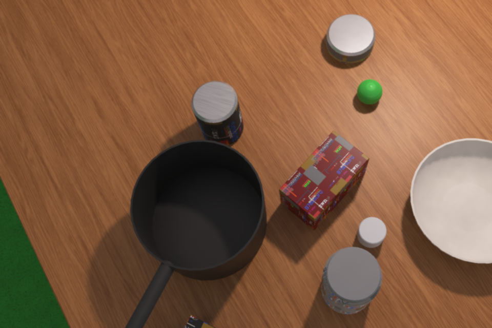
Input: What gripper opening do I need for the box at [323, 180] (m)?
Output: I'd put it at 0.086m.
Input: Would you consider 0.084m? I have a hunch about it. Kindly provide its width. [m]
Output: I'd put it at 0.086m.
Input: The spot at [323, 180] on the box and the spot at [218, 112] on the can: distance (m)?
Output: Looks like 0.194m.
